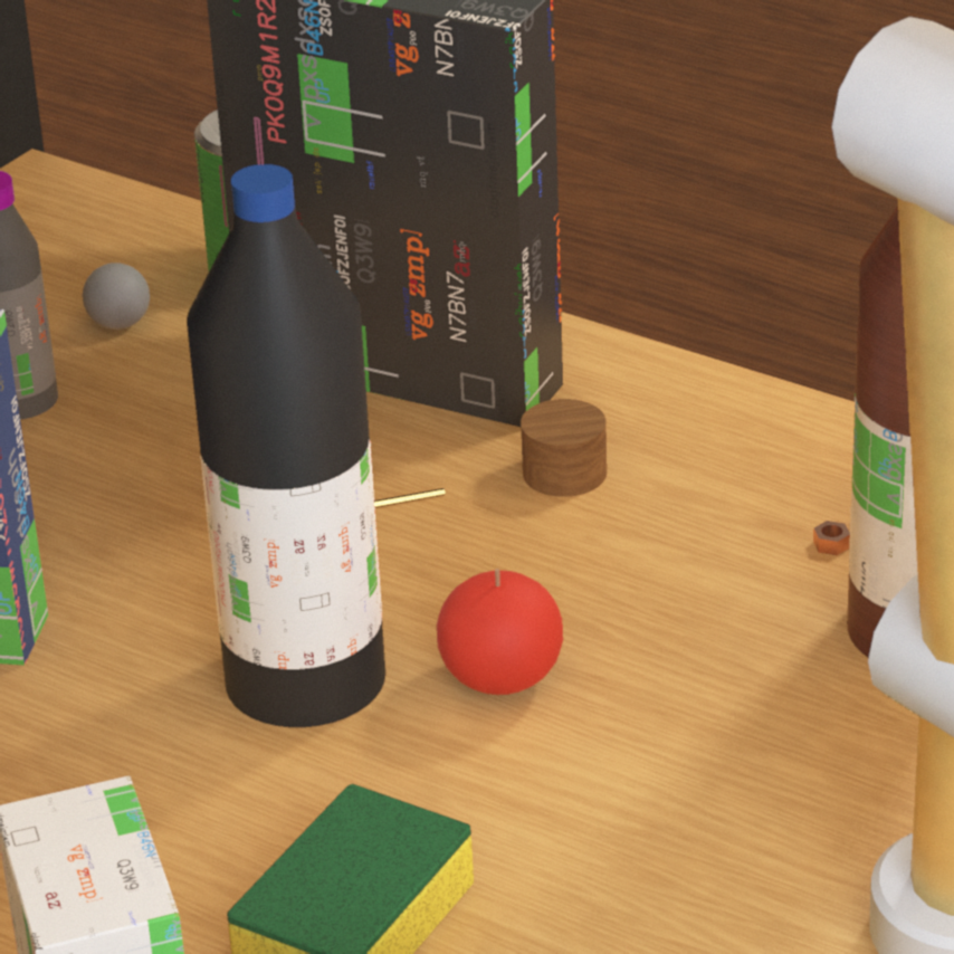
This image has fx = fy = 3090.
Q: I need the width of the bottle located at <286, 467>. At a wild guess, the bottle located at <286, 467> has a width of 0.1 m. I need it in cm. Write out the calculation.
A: Distance from the camera ~ 158.8 cm
Edge pixels: (200, 454), (369, 437)
Size in pixels = sqrt((369 - 200)**2 + (454 - 437)**2) = 170 px
True size = distance from the camera * size in pixels / focal length = 158.8 * 170 / 3090 = 8.7 cm
